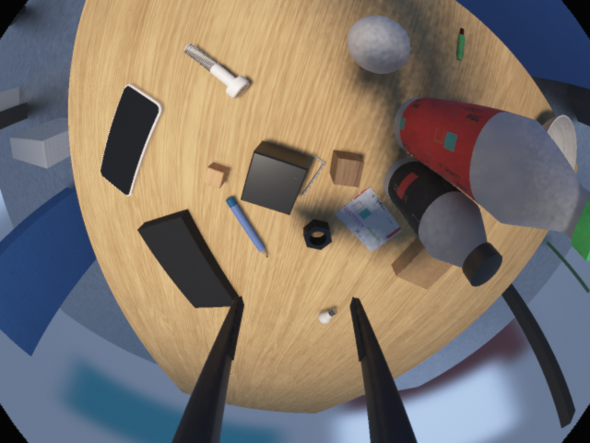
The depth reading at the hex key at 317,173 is 229 millimetres.
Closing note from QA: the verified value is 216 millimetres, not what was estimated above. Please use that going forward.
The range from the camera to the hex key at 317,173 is 216 millimetres.
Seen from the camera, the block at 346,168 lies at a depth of 182 millimetres.
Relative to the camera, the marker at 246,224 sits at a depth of 243 millimetres.
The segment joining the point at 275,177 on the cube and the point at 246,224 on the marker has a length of 89 millimetres.
